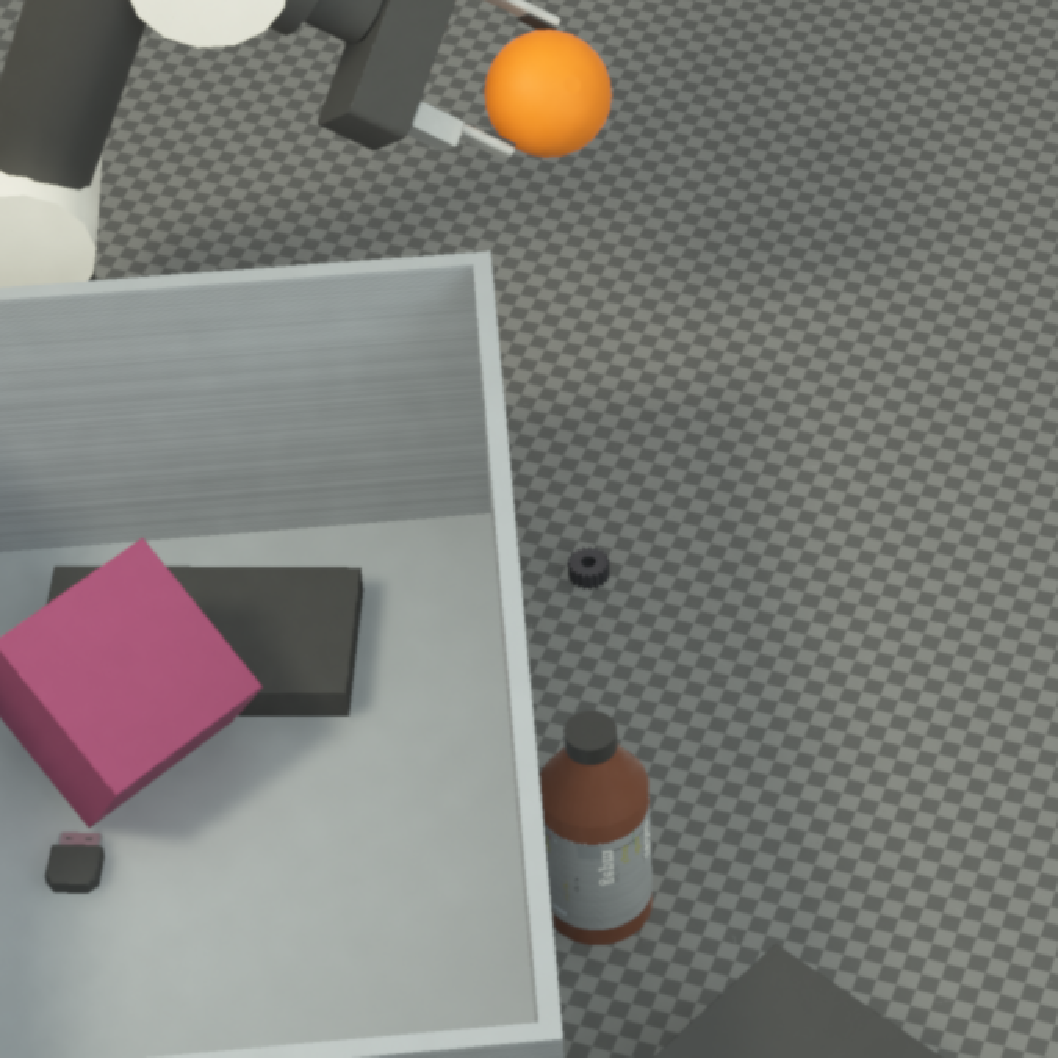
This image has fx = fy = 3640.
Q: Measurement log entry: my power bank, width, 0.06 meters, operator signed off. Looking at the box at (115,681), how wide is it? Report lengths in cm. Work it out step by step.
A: Distance: about 218.5 cm
Endpoints: (26, 751), (201, 611)
Size in pixels = sqrt((201 - 26)^2 + (751 - 611)^2) = 224 px
Physical size = distance * size in pixels / focal length = 218.5 * 224 / 3640 = 13.4 cm
